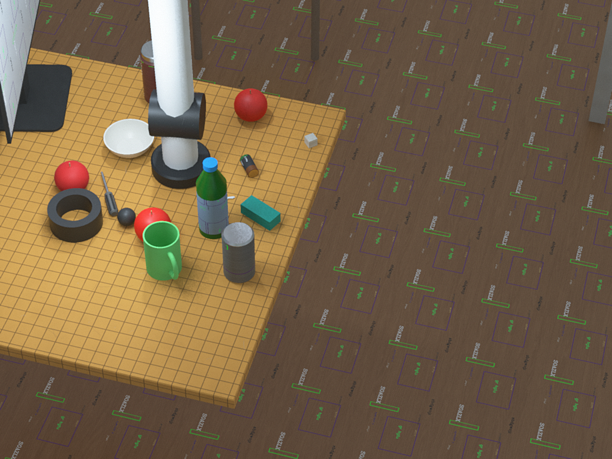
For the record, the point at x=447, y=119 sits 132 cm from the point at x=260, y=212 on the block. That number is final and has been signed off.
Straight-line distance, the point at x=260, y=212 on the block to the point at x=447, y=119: 132 cm.
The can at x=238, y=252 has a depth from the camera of 243 cm.
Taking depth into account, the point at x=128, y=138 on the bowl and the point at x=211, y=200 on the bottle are 30 cm apart.
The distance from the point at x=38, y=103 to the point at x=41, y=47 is 124 cm.
